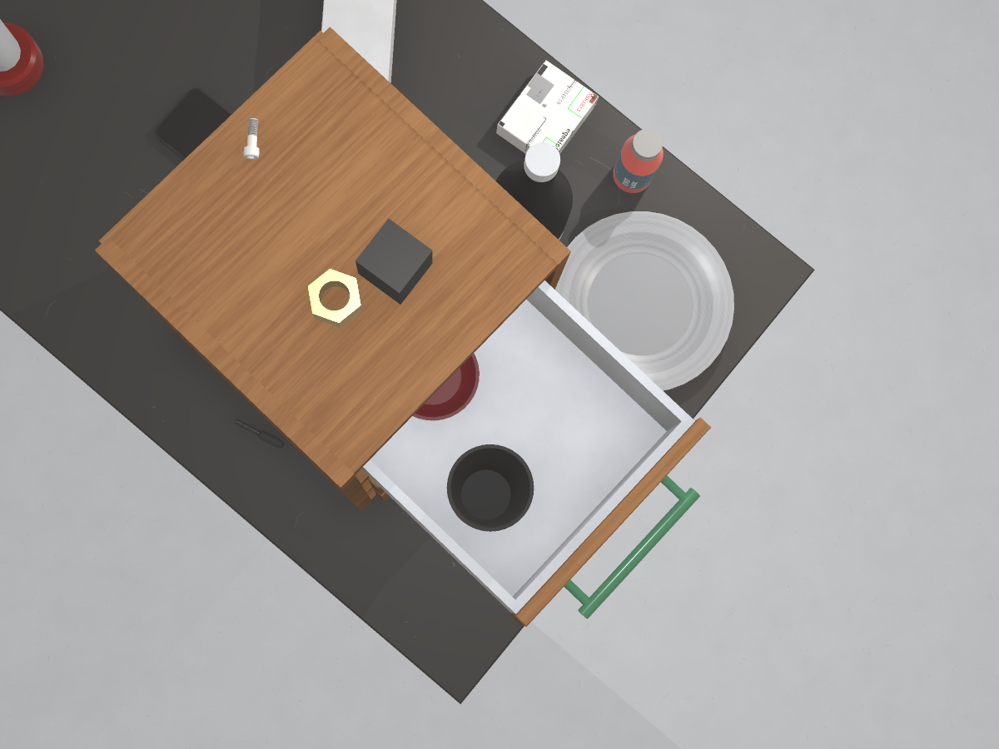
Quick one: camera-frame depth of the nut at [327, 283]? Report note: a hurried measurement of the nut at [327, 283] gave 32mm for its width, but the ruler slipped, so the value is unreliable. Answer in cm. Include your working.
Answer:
Actual span ≈ 3.8 cm
Edges: (310, 302), (359, 294)
Span in the image = √((359 - 310)² + (302 - 294)²) = 50 px
Focal length ≈ 1330 px
Distance from the camera = focal length × actual span / span in the image = 1330 × 3.8 / 50 = 101.1 cm
